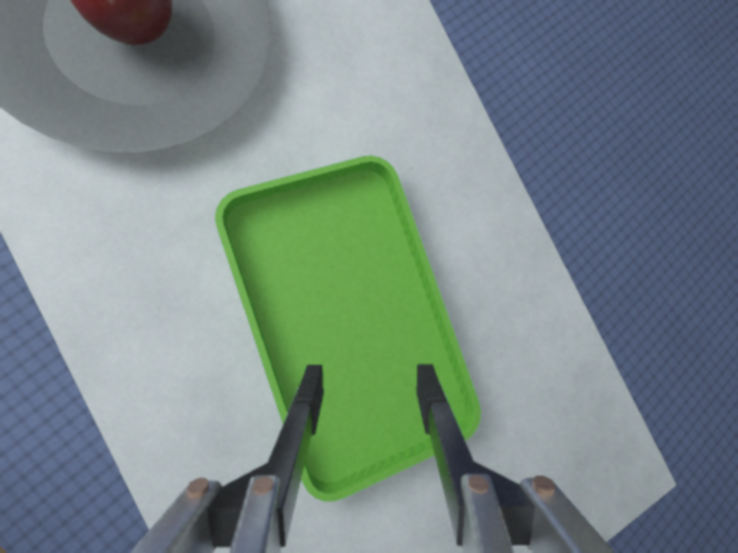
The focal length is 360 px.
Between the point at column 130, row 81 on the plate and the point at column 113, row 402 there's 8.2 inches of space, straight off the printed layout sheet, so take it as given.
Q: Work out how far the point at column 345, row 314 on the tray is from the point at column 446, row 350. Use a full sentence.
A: The straight-line distance between the point at column 345, row 314 on the tray and the point at column 446, row 350 is 3.1 inches.
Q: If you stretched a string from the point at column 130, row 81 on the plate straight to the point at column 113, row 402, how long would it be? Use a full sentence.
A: Measured in 3D, the distance from the point at column 130, row 81 on the plate to the point at column 113, row 402 is 8.2 inches.
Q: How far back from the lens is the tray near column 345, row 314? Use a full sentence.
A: Measured from the camera, the tray near column 345, row 314 is 9.9 inches away.
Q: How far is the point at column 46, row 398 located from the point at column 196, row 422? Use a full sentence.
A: The straight-line distance between the point at column 46, row 398 and the point at column 196, row 422 is 3.4 inches.
